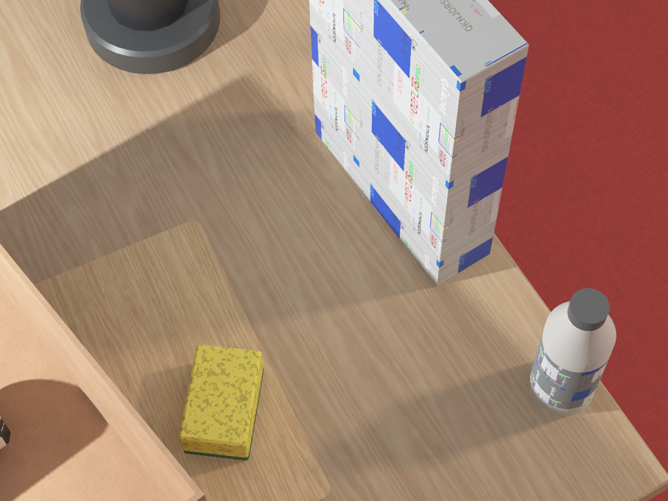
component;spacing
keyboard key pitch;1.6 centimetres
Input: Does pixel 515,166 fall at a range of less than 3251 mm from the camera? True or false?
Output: True.
